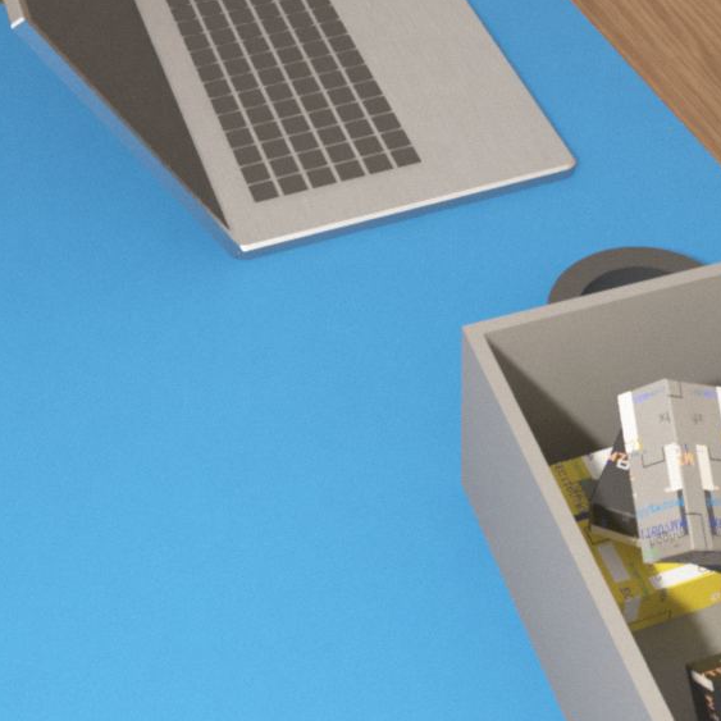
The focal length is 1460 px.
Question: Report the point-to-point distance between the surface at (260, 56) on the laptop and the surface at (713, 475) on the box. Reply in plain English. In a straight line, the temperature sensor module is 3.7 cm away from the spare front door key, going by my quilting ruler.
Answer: Roughly 53.3 cm in a straight line.

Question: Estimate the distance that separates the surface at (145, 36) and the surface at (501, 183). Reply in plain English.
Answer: I get 27.6 cm.

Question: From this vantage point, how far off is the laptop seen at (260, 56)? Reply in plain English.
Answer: The laptop seen at (260, 56) sits about 102.3 cm away.

